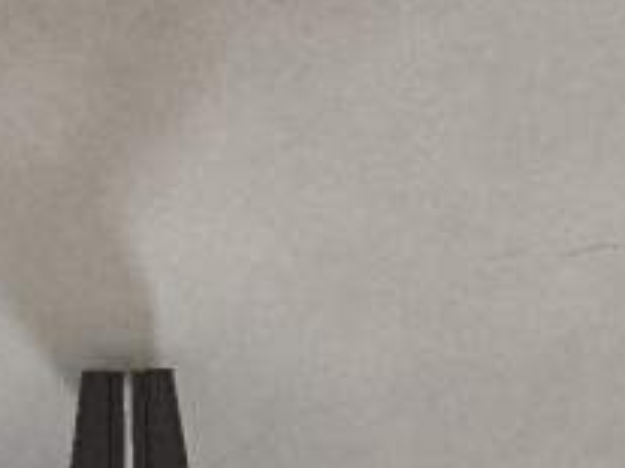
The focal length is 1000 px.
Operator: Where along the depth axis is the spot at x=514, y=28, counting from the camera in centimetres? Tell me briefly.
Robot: Somewhere near 13.7 centimetres.
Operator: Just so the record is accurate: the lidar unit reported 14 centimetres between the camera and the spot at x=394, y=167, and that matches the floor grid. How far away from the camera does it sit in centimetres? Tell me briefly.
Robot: 14 centimetres from the camera.
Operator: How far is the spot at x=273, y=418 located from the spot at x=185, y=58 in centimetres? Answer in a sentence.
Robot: It comes to 6.7 centimetres.
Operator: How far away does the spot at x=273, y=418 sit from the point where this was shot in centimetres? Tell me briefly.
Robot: Depth: 16.1 centimetres.
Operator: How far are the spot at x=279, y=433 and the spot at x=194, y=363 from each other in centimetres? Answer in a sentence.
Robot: I get 2.3 centimetres.
